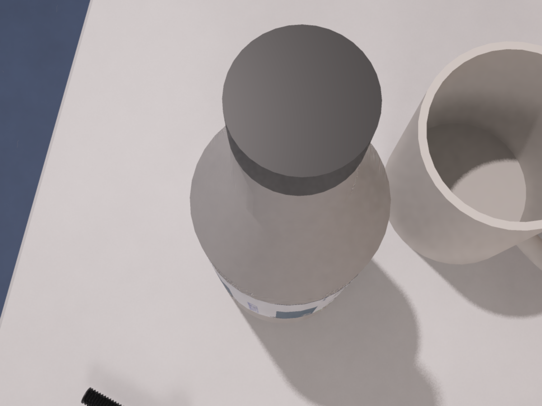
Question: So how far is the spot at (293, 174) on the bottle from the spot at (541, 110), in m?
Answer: Looks like 0.216 meters.

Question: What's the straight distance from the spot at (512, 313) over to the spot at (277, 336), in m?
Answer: Just about 0.108 meters.

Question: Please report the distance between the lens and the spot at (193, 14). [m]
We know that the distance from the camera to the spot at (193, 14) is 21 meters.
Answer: That 21 meters doesn't fit this picture. I'd estimate 0.404 meters.

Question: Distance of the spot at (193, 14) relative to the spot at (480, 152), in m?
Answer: About 0.154 meters.

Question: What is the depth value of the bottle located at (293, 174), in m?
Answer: I'd estimate 0.151 meters.

